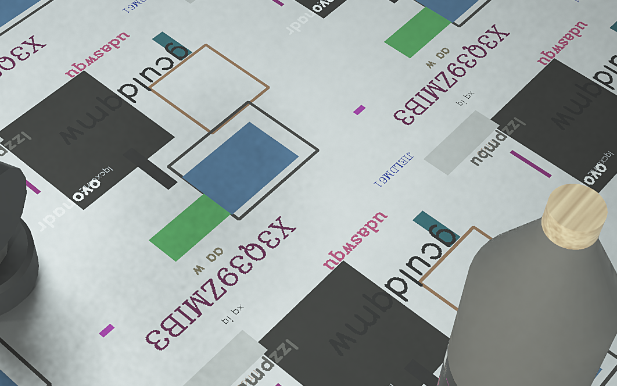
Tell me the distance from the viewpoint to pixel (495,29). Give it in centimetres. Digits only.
110.7

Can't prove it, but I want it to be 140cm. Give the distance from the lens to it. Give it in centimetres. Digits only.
110.7

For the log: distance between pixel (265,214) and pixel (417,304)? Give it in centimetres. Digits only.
14.7

